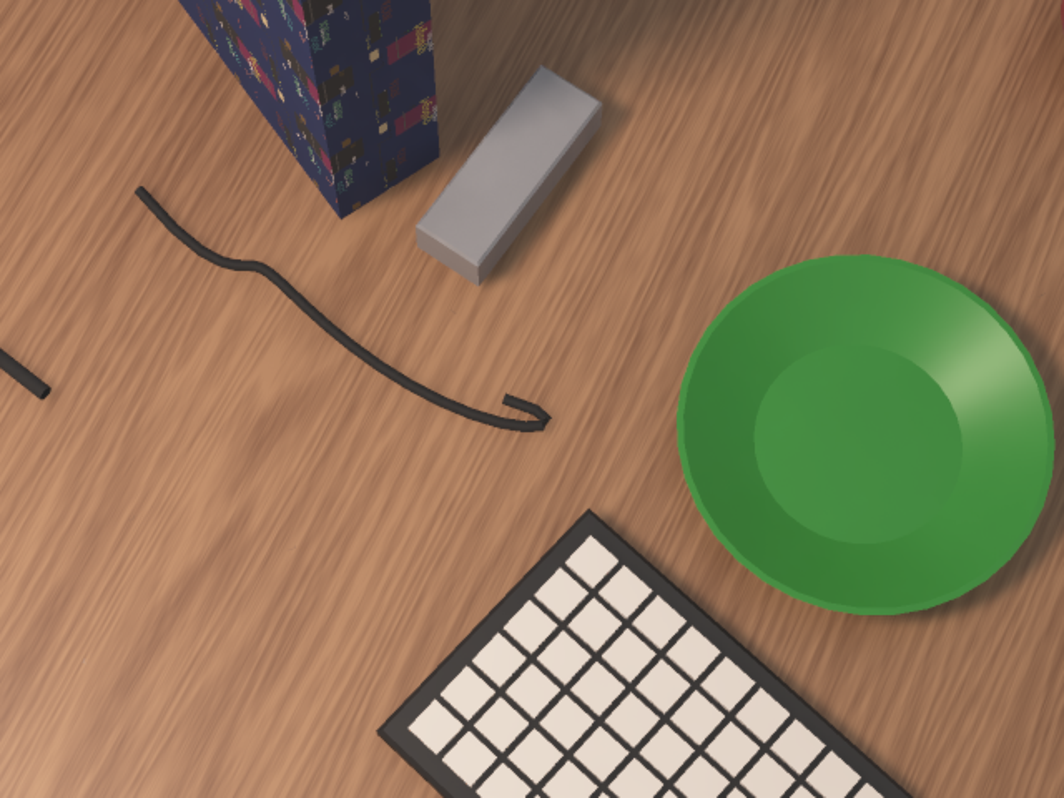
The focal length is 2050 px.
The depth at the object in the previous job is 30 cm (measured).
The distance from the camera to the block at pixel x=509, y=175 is 90.8 cm.
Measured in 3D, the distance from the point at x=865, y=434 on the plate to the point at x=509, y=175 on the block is 19.4 cm.
